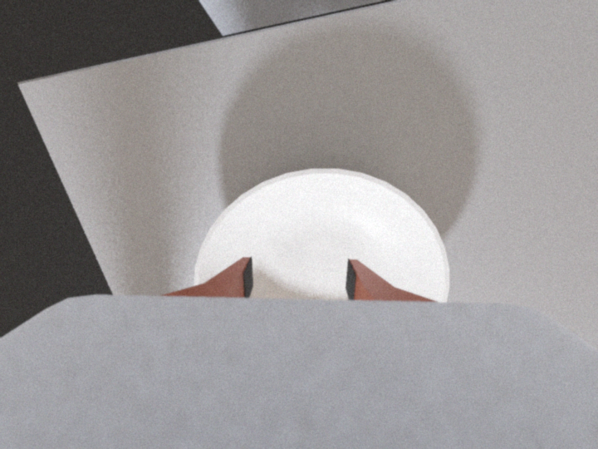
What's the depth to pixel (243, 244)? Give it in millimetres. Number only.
187
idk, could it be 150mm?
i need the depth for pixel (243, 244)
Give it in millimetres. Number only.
187
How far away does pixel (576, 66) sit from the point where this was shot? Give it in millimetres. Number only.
166
